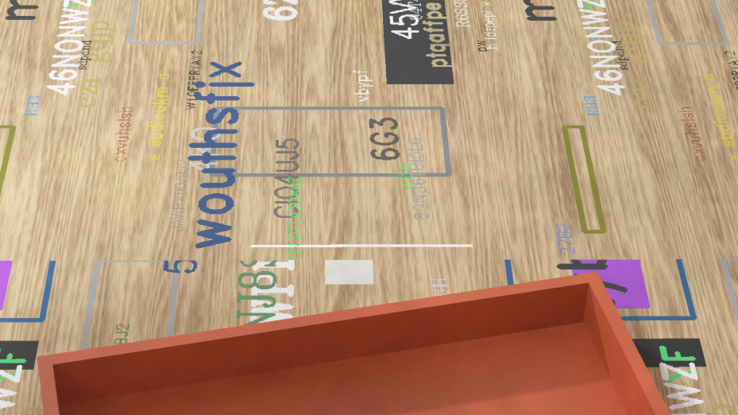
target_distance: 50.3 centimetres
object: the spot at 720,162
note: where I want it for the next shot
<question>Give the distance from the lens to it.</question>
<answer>~104.1 centimetres</answer>
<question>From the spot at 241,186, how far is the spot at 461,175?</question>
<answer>~14 centimetres</answer>
